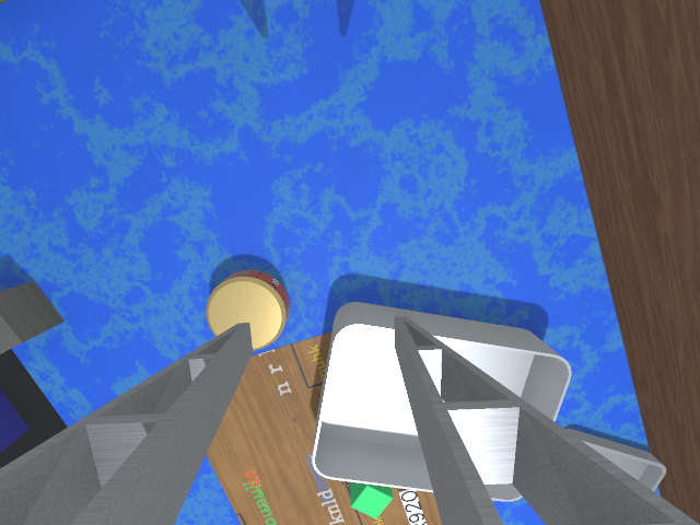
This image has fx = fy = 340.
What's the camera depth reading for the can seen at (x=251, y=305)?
It's about 360 mm away.

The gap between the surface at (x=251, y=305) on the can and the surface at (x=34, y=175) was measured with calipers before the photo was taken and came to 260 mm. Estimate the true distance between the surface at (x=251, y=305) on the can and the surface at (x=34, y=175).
It comes to 260 mm.

